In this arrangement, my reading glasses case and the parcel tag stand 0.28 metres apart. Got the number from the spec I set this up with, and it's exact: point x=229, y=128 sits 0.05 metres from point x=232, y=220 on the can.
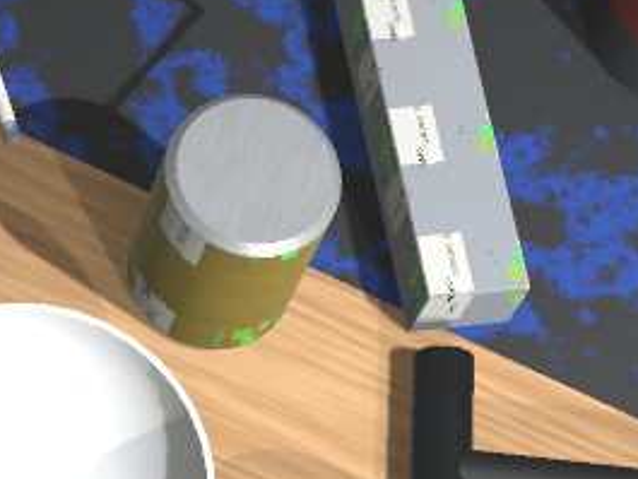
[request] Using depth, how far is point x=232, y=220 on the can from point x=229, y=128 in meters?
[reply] 0.05 metres
